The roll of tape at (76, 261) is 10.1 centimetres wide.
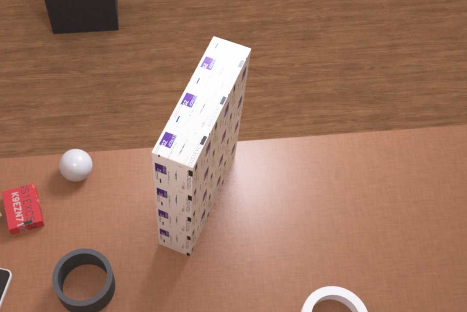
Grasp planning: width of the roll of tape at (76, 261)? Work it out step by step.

Physical size ≈ 10.1 cm (given)
So the width is 10.1 cm.
